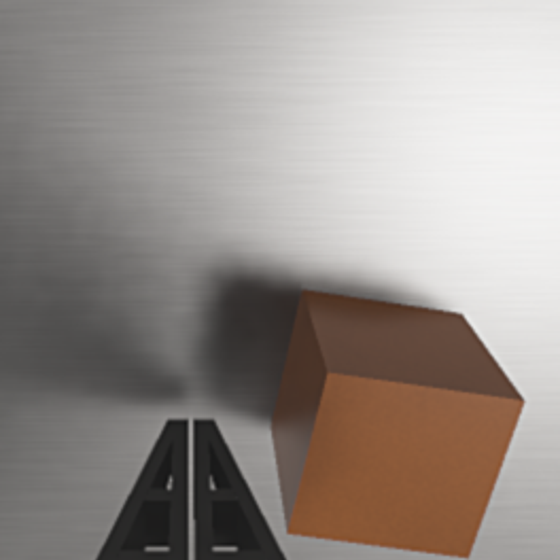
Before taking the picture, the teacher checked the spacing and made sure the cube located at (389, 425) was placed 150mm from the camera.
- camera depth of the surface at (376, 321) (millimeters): 170
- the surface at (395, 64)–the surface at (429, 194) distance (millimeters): 29
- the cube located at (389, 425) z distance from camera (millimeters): 150
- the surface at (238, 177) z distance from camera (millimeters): 166
